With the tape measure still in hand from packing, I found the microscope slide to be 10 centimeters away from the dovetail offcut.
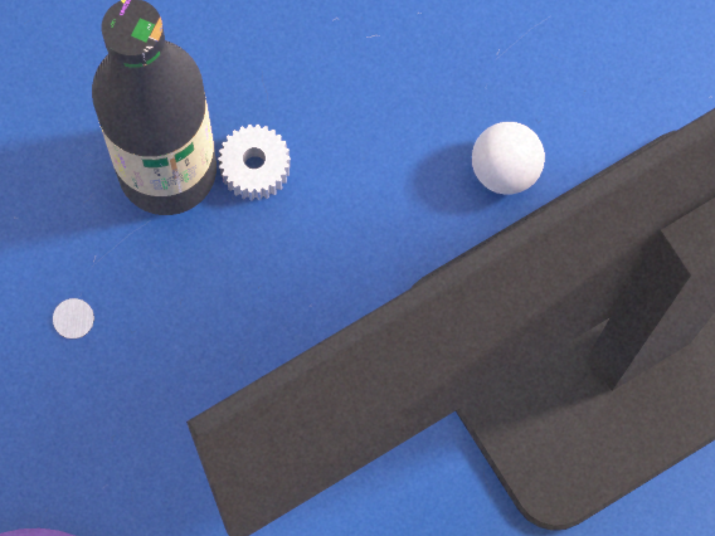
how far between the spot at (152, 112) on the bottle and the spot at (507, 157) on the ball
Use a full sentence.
Going straight from the spot at (152, 112) on the bottle to the spot at (507, 157) on the ball covers 23 centimeters.

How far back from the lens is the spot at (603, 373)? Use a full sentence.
In camera coordinates, the spot at (603, 373) has a depth of 120 centimeters.

